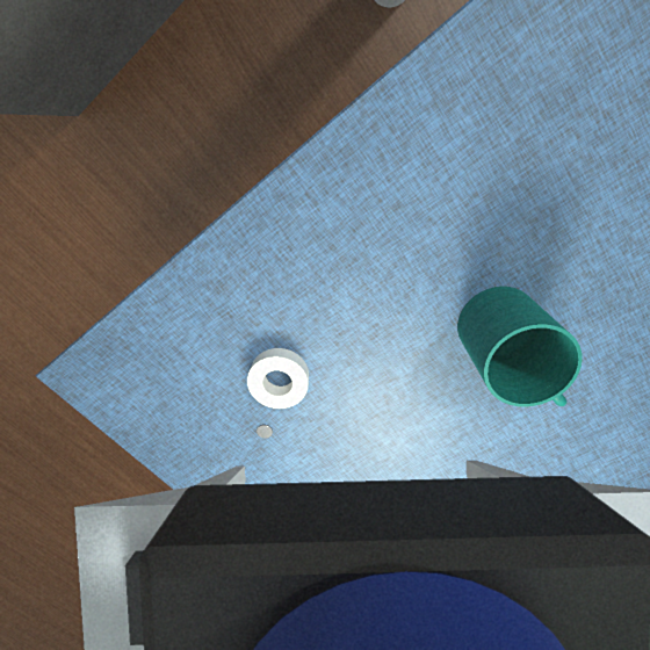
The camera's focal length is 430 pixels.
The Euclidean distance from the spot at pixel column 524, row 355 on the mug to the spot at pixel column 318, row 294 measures 8 inches.
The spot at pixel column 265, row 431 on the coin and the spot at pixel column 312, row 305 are 7 inches apart.
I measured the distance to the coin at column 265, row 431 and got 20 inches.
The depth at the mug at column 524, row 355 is 17 inches.
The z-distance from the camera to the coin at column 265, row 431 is 20 inches.
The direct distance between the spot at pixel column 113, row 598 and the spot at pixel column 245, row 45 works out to 40 inches.
